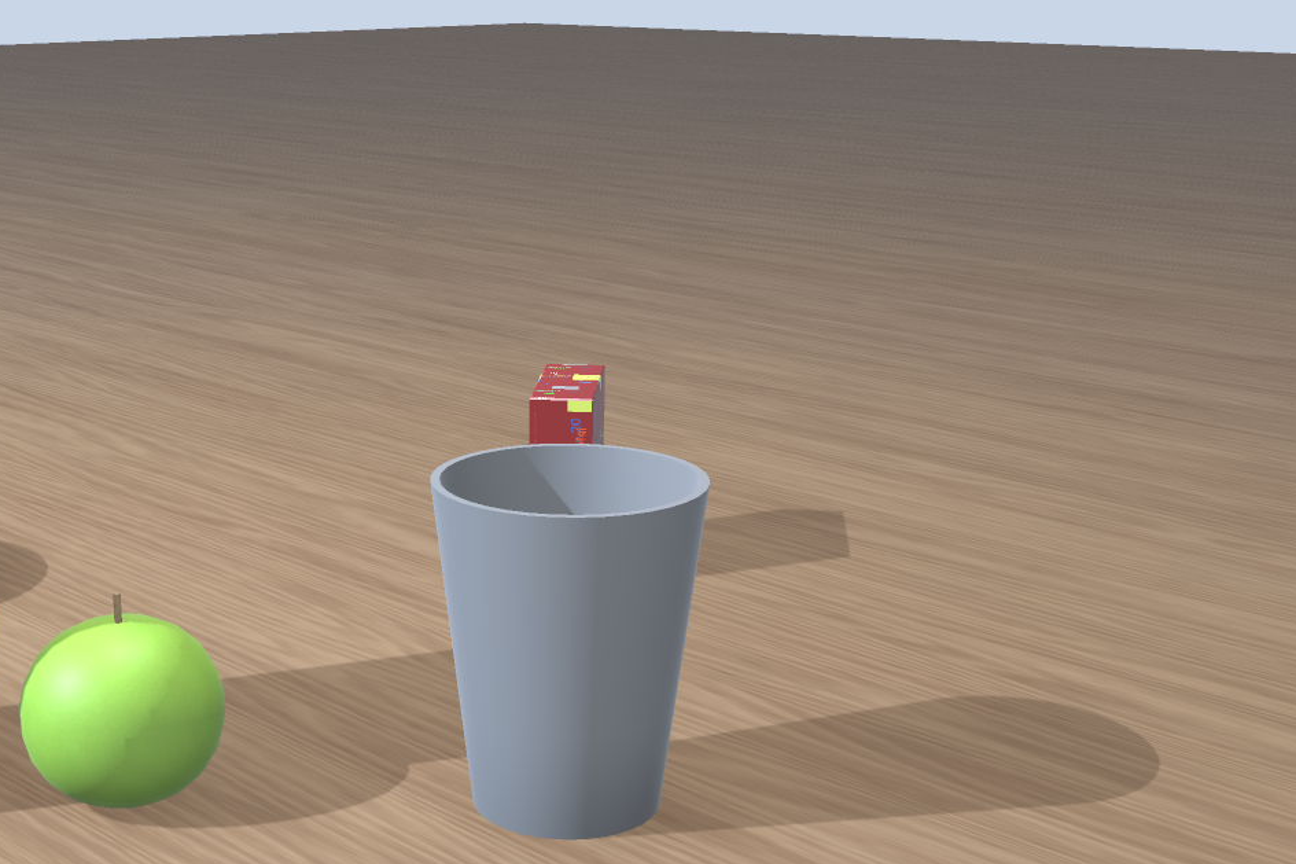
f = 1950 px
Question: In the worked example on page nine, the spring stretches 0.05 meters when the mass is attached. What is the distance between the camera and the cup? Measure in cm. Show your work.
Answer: True size ≈ 7.5 cm
Edge pixels: (452, 641), (684, 641)
Apparent size = 684 − 452 = 232 px
Distance = focal length × true size ÷ apparent size = 1950 × 7.5 ÷ 232 = 63.0 cm
